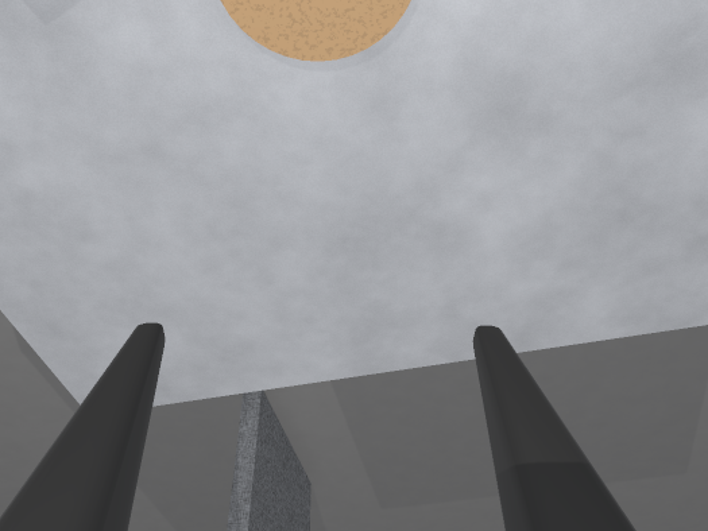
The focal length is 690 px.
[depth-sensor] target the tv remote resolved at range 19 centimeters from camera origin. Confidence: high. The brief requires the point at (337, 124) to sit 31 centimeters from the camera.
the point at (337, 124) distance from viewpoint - 35 centimeters.
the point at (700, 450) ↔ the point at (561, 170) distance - 218 centimeters.
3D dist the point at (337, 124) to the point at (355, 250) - 9 centimeters.
